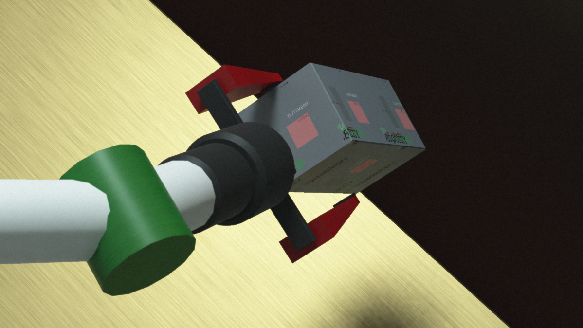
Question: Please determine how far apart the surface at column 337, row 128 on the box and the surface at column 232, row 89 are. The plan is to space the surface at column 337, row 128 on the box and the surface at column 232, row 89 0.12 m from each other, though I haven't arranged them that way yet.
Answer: 0.1 m

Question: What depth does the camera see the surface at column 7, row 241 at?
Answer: 0.605 m

